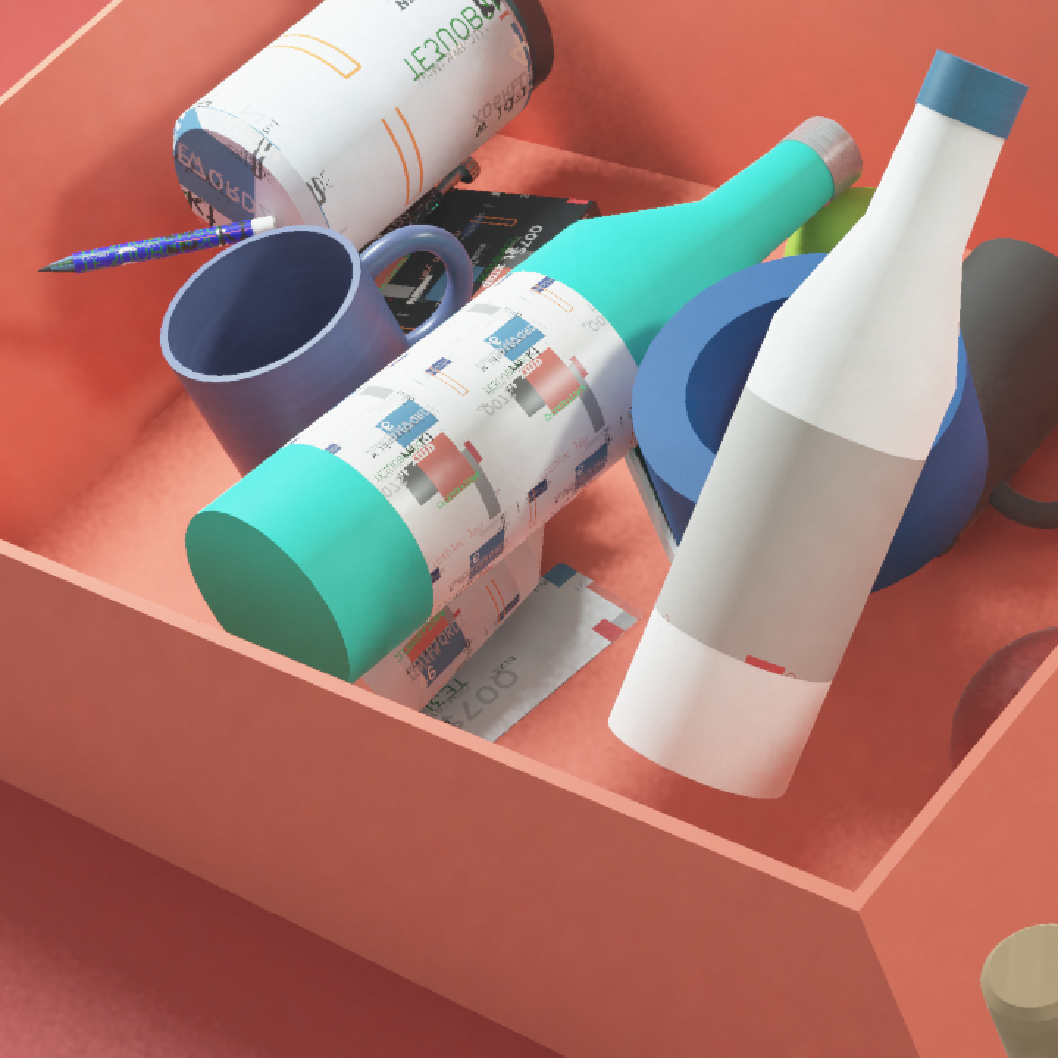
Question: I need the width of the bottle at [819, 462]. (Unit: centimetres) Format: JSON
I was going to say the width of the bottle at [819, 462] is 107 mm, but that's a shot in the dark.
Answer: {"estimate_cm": 5.9}

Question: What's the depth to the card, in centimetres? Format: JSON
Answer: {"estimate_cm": 123}

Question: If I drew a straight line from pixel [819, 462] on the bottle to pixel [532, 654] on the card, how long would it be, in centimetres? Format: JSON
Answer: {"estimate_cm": 28.2}

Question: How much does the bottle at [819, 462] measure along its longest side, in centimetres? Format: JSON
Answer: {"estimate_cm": 23.1}

